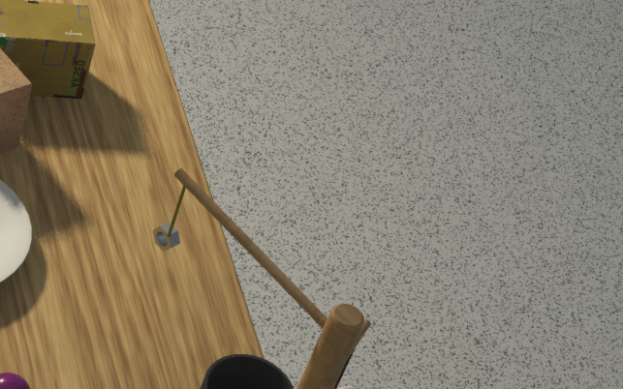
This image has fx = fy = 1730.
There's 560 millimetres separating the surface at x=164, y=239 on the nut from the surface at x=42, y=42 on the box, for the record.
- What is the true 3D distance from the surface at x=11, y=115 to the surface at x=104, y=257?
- 148 millimetres
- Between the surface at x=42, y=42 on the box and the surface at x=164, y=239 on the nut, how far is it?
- 560 millimetres
